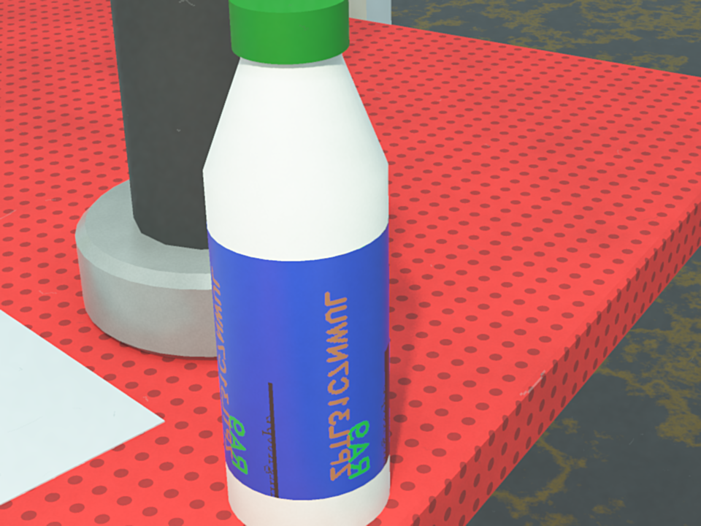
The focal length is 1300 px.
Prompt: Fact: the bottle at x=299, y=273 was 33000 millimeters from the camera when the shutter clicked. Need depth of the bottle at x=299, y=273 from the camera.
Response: Roughly 332 millimeters. The 33000 millimeters figure must have the wrong number or unit.

